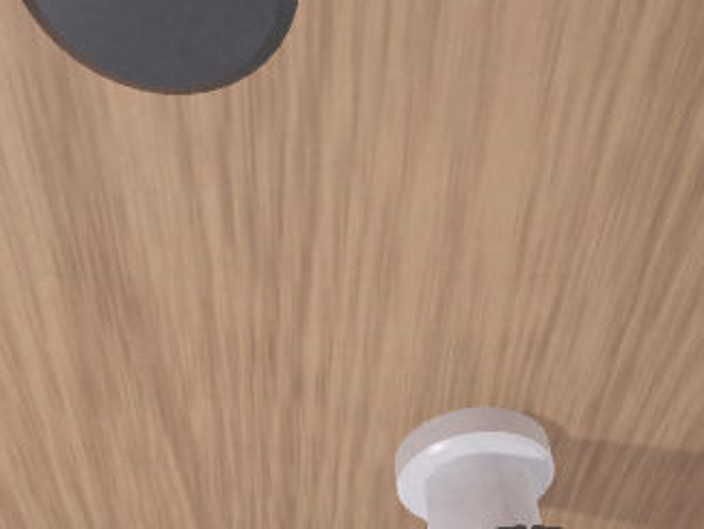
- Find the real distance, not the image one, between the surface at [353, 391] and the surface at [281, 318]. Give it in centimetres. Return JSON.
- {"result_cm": 6.4}
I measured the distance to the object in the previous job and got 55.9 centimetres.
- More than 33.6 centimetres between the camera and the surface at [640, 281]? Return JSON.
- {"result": true}
